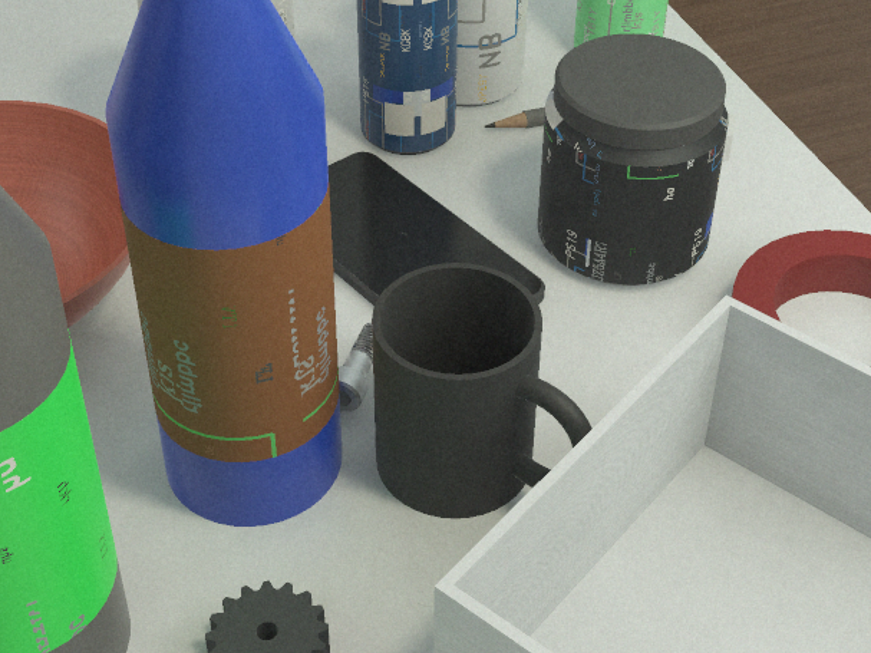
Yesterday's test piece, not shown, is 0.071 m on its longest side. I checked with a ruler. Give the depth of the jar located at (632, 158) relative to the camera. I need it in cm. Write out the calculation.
Real span ≈ 8.4 cm
Edge pixels: (543, 144), (720, 174)
Apparent span = √((720 − 543)² + (174 − 144)²) = 180 px
Focal length ≈ 1440 px
Depth = focal length × real span ÷ apparent span = 1440 × 8.4 ÷ 180 = 67.2 cm
